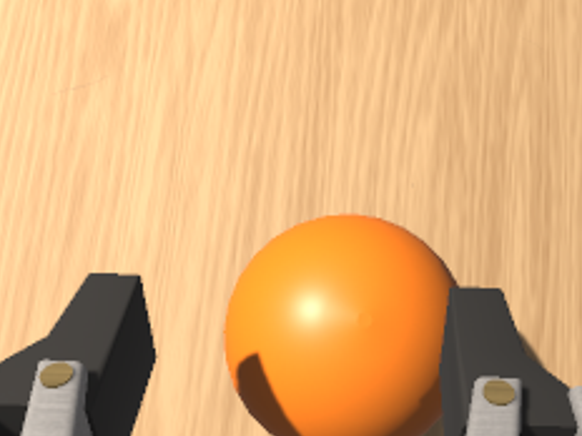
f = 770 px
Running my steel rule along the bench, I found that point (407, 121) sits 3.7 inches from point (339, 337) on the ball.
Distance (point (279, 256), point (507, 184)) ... 3.5 inches
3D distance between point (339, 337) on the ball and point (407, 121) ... 3.7 inches
